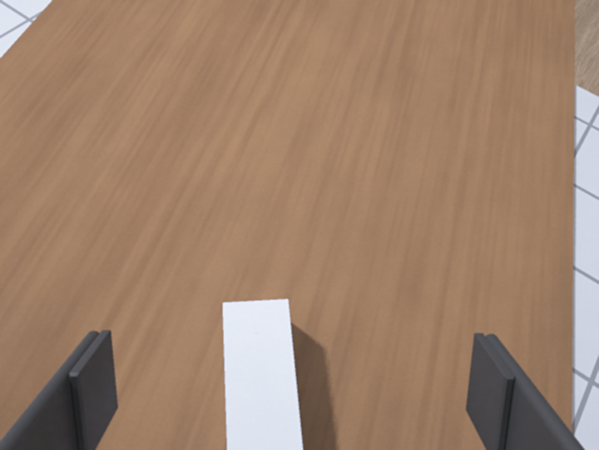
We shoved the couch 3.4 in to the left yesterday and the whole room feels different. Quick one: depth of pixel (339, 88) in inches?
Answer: That's 10.1 in.
